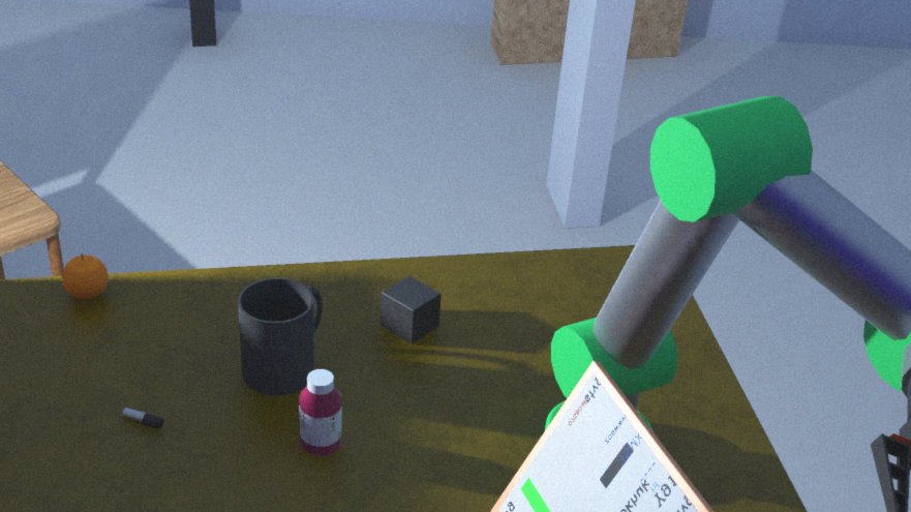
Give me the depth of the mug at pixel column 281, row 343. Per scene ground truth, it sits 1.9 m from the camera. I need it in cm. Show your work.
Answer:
Depth ≈ 190.0 cm (as stated)
So the depth is 190.0 cm.
